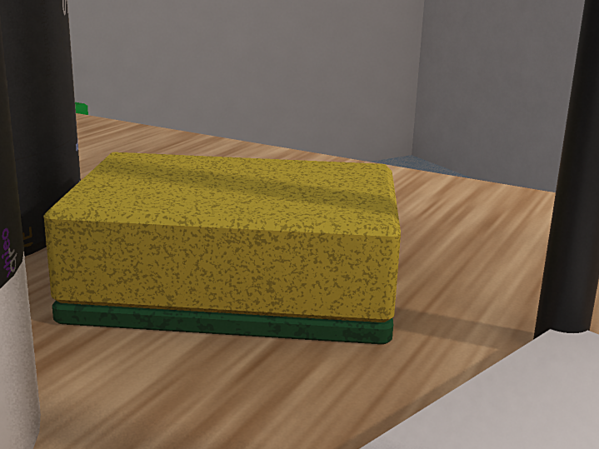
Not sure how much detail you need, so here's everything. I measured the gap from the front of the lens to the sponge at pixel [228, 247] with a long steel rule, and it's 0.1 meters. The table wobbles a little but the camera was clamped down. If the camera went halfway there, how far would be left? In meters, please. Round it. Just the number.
0.05
